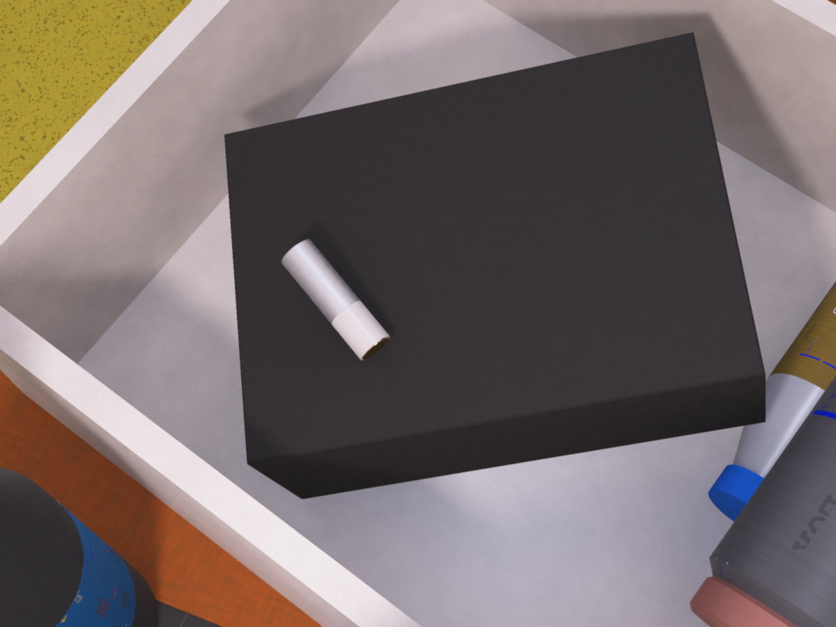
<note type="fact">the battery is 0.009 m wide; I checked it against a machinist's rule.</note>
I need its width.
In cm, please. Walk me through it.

Physical span ≈ 0.9 cm (given)
There's nothing to calculate: the width is 0.9 cm.
